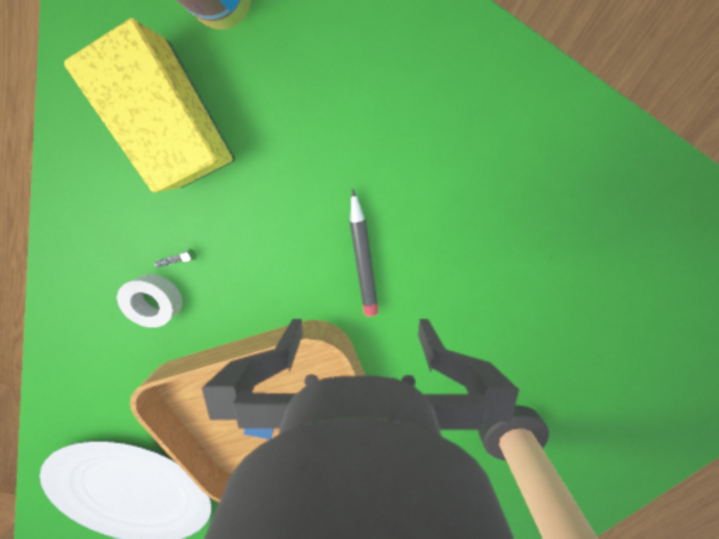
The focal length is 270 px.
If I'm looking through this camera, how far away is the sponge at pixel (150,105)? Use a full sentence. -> The camera is separated from the sponge at pixel (150,105) by 20.8 centimeters.
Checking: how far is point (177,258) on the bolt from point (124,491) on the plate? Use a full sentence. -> As the crow flies, point (177,258) on the bolt to point (124,491) on the plate is 45.8 centimeters.
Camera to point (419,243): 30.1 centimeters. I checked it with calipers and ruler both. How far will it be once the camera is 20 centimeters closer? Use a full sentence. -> That comes to 10.1 centimeters.
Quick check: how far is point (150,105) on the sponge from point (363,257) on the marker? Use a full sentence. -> A string stretched from point (150,105) on the sponge to point (363,257) on the marker would measure 21.9 centimeters.
